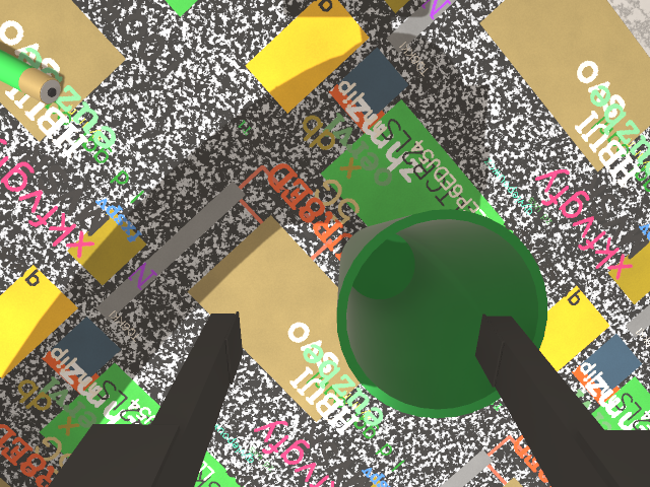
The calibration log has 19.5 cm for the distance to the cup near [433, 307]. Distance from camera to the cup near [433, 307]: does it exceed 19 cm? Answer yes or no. Yes
